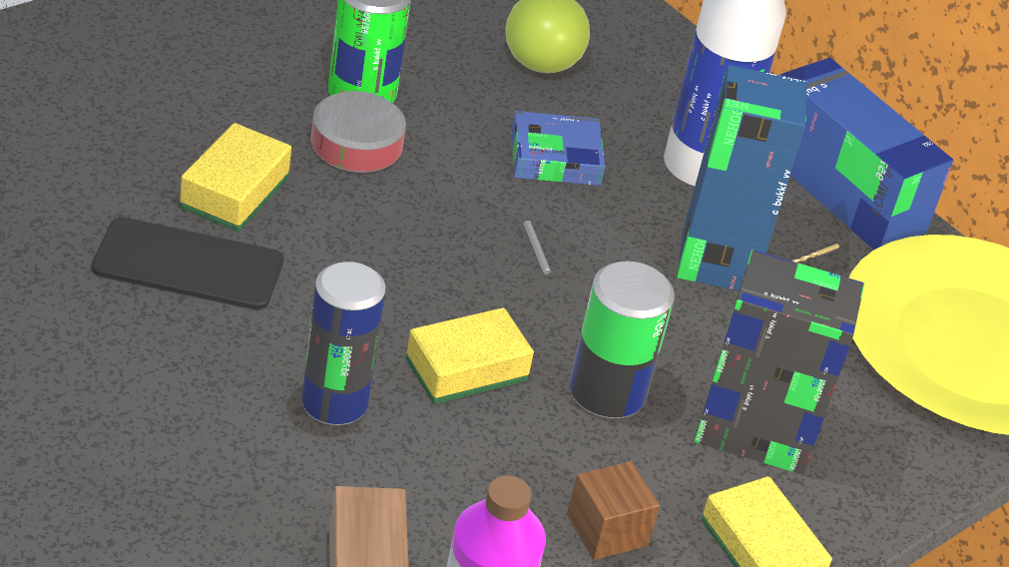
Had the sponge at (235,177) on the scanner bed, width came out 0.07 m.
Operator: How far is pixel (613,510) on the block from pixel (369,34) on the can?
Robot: ~0.57 m
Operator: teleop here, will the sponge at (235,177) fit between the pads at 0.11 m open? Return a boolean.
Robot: true
